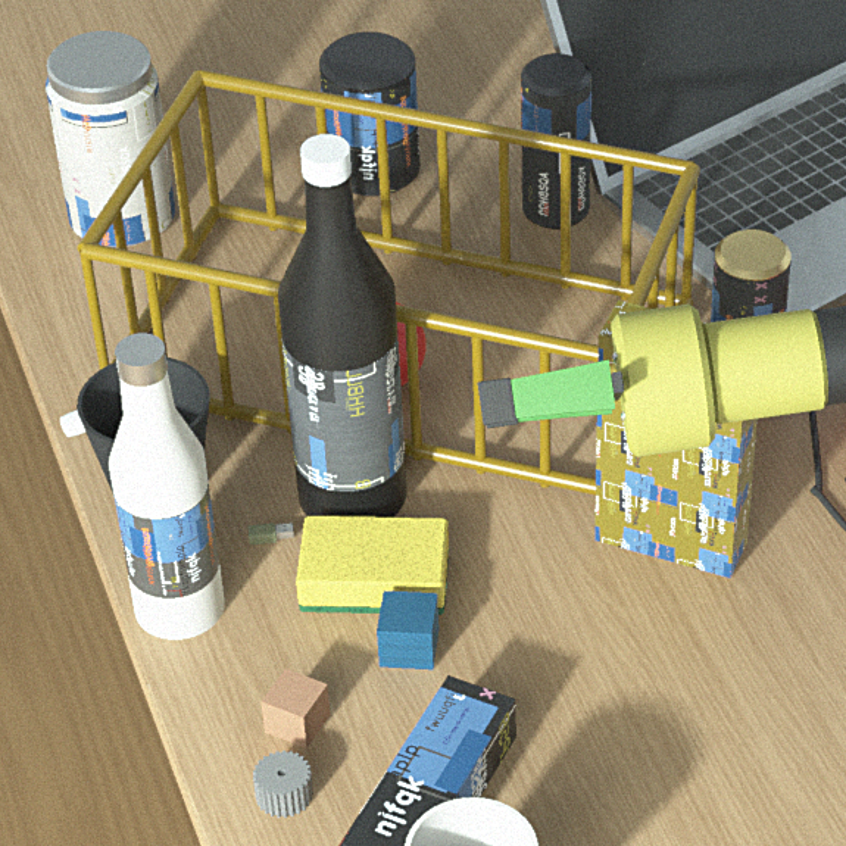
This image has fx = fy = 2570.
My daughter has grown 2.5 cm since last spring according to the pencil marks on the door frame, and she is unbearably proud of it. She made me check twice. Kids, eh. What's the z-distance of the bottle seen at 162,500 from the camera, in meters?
1.61m
